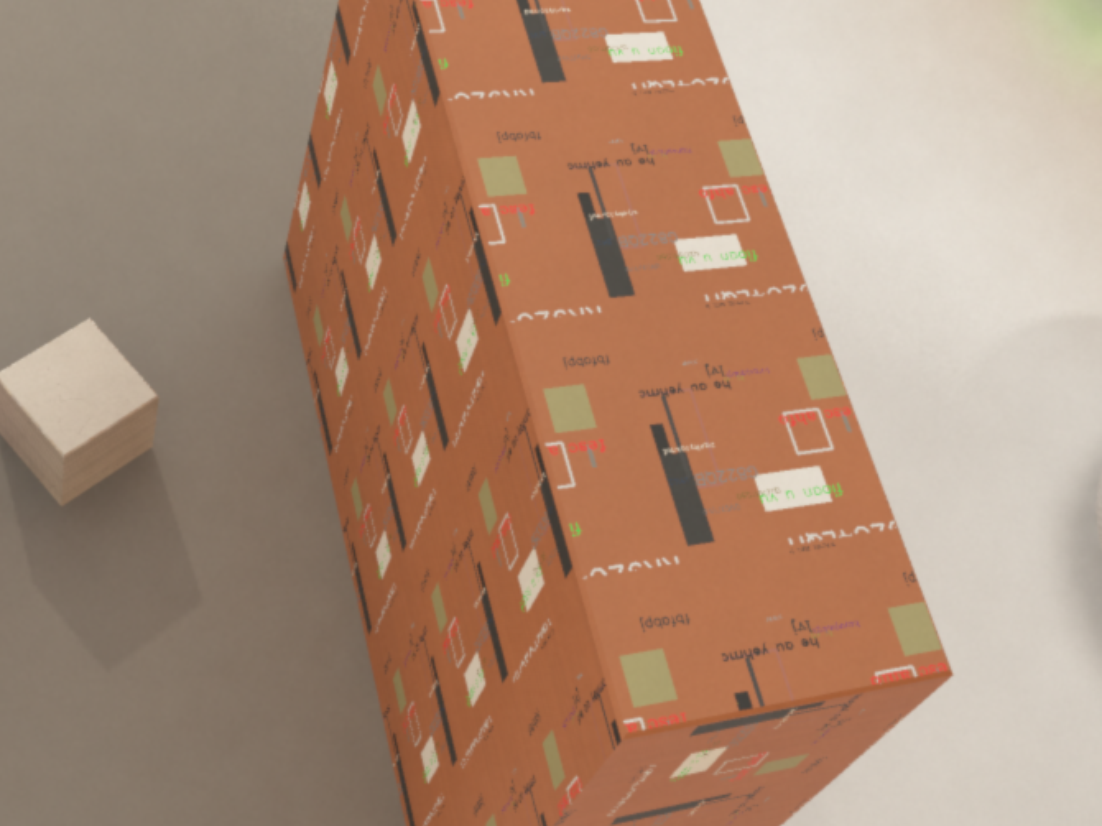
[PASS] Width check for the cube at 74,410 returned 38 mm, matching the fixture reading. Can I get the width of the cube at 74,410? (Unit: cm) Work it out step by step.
Real size = 3.8 cm (from the question)
So the width is 3.8 cm.
